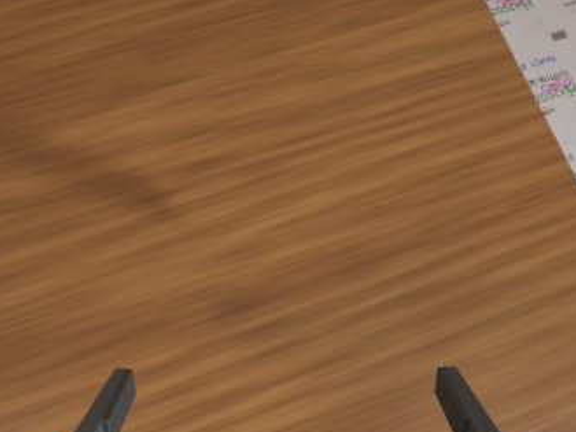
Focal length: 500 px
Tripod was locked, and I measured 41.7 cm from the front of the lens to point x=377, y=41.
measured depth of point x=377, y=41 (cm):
41.7
